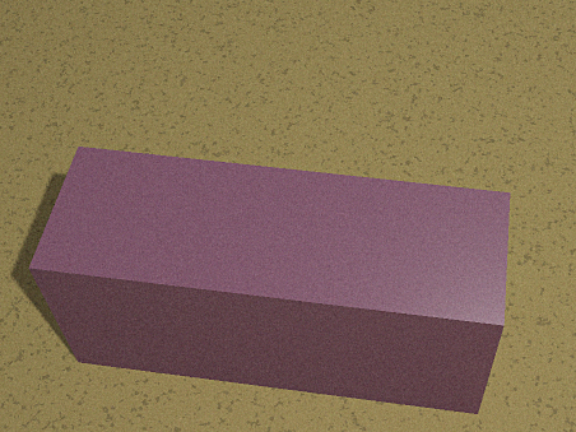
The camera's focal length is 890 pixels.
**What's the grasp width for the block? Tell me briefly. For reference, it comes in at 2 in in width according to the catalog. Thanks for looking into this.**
2 in

